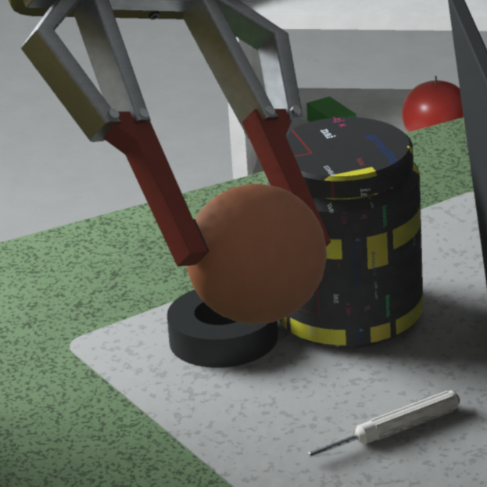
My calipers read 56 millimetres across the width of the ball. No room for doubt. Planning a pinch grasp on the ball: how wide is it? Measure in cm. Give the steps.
True span: about 5.6 cm (from the question)
There's nothing to calculate: the width is 5.6 cm.
